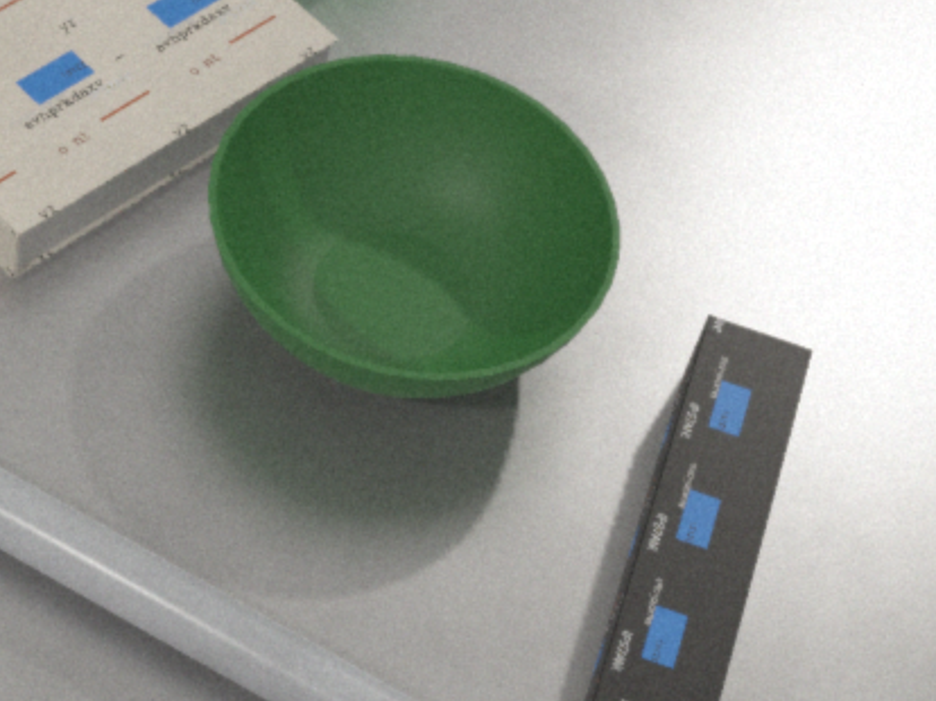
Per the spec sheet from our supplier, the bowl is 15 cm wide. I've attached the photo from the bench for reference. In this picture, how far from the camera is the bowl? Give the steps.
True size = 15.0 cm (as stated)
Opposite edges: (211, 226), (618, 226)
Size in pixels = 618 - 211 = 407 px
Focal length ≈ 2810 px
Distance = focal length × true size / size in pixels = 2810 × 15.0 / 407 = 103.6 cm
